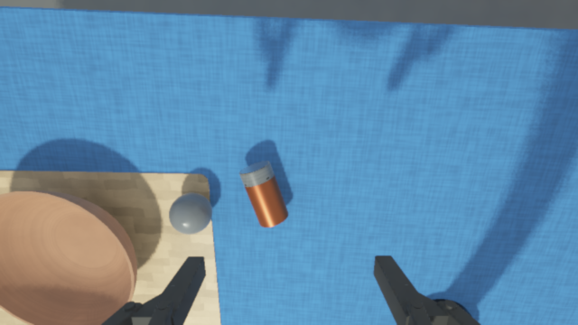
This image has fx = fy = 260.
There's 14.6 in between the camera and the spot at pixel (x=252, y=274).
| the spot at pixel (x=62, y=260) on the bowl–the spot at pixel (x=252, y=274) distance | 10.5 in |
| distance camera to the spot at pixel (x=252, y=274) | 14.6 in |
